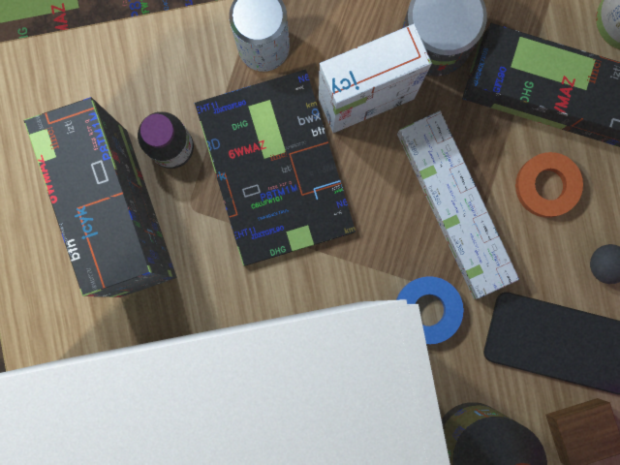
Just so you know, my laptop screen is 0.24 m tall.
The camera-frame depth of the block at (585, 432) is 1.143 m.
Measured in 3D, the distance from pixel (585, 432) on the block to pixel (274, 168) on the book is 0.398 m.
